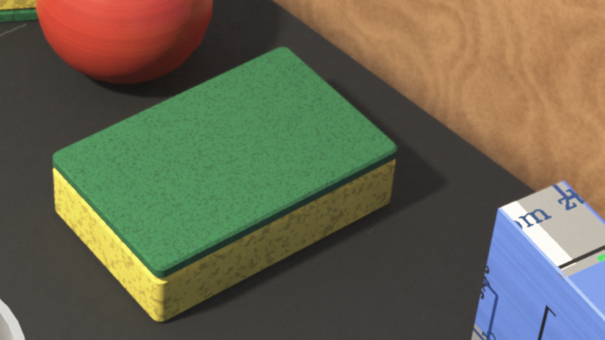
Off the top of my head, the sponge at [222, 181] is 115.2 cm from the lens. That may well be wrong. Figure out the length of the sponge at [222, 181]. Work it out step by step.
Distance ~ 68.9 cm
Edges: (89, 247), (354, 107)
Size in pixels = sqrt((354 - 89)**2 + (247 - 107)**2) = 300 px
Focal length ~ 1800 px
Real size = distance * size in pixels / focal length = 68.9 * 300 / 1800 = 11.5 cm
